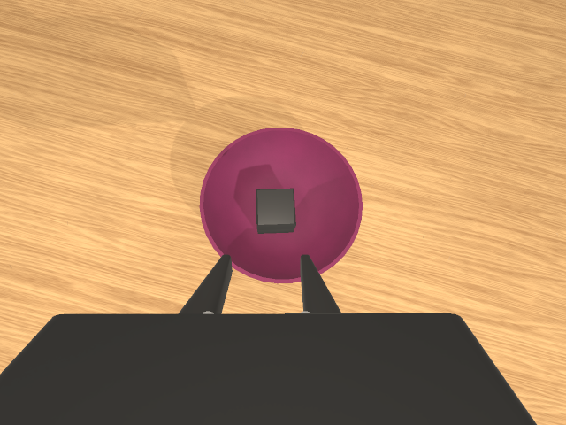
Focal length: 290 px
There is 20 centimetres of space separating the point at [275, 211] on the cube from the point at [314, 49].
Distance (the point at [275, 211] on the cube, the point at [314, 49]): 20 centimetres
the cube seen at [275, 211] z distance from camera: 23.3 centimetres
